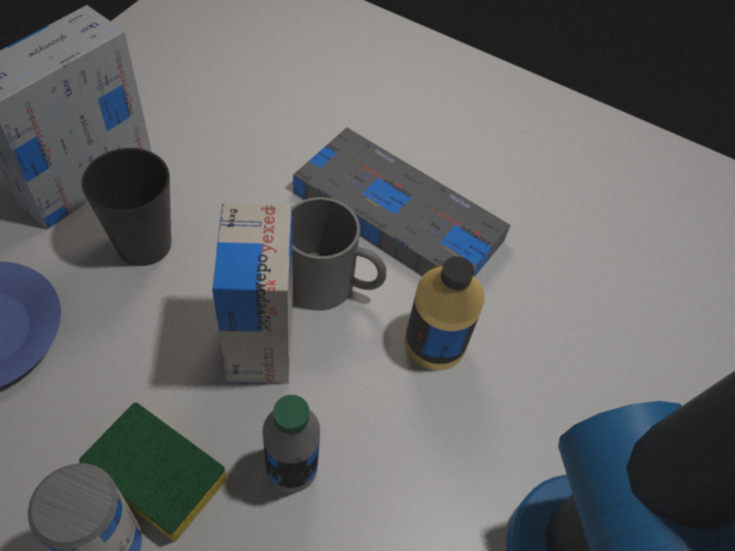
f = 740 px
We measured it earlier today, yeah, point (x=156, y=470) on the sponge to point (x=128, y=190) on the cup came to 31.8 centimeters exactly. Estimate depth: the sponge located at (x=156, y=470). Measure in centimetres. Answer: The camera is 68.1 centimeters from the sponge located at (x=156, y=470).
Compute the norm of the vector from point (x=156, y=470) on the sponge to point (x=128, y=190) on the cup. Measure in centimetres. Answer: It's 31.8 centimeters.
